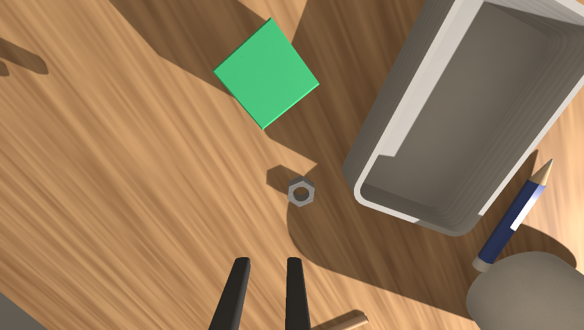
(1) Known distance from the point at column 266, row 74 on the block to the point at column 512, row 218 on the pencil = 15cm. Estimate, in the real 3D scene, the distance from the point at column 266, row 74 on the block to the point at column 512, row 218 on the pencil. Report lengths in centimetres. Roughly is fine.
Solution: 15
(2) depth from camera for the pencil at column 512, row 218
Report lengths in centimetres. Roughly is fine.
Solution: 14
